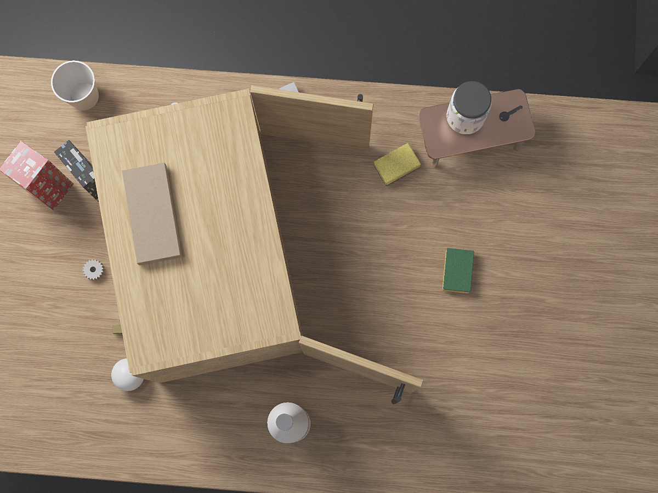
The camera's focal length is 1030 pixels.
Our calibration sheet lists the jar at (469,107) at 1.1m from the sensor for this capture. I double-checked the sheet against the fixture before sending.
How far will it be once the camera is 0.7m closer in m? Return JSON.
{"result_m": 0.4}
